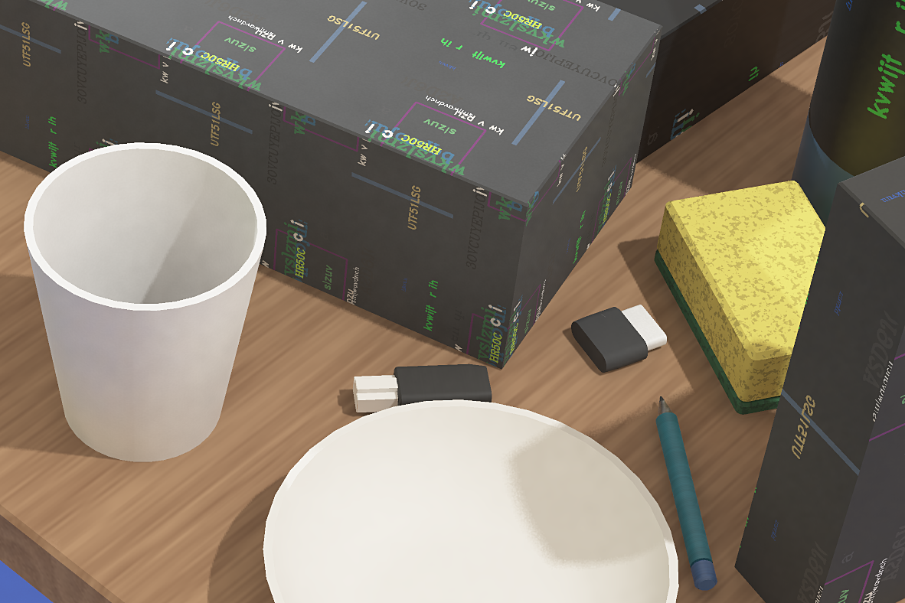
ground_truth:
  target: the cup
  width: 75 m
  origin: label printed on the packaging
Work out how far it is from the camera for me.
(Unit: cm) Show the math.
75 m can't be right, so I'll go by the picture.
Real size: about 7.5 cm
Opposite edges: (44, 323), (255, 276)
Size in pixels = sqrt((255 - 44)^2 + (323 - 276)^2) = 216 px
Focal length: about 2670 px
Depth = focal length * real size / size in pixels = 2670 * 7.5 / 216 = 92.7 cm
